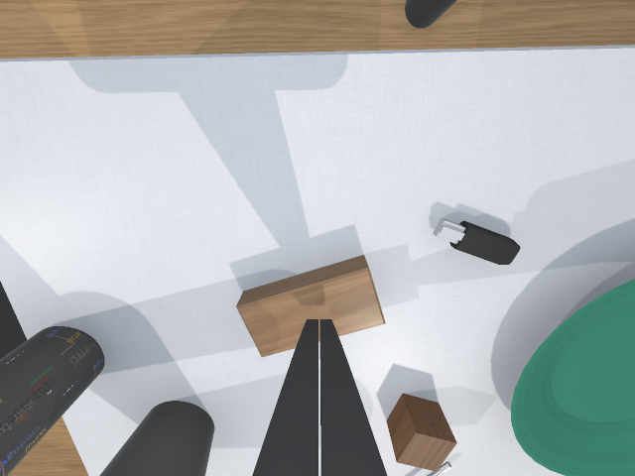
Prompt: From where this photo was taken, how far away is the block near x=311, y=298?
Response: 181 millimeters

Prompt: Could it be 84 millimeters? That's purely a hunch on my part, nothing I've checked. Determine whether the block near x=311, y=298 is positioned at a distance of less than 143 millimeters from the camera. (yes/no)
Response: no

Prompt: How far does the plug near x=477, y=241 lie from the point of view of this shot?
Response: 178 millimeters

